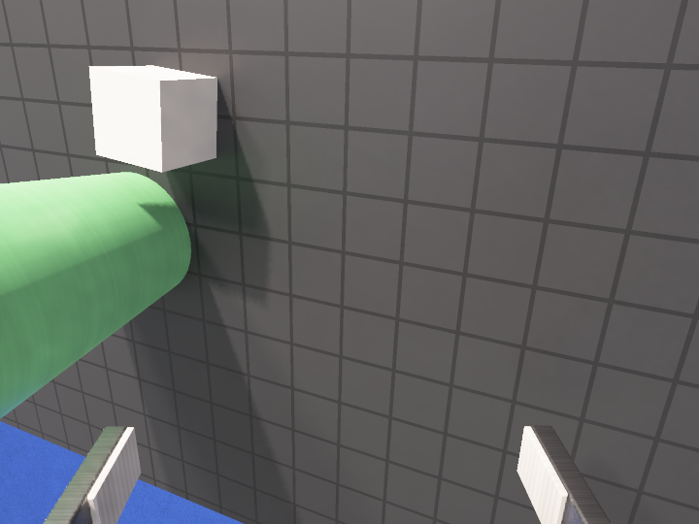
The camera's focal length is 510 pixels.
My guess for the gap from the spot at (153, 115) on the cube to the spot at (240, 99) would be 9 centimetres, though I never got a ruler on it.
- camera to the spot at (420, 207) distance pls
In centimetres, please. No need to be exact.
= 16
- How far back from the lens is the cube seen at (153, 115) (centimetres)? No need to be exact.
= 15
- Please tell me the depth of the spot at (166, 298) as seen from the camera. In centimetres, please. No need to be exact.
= 22
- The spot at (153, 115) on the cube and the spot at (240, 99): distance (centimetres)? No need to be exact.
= 3
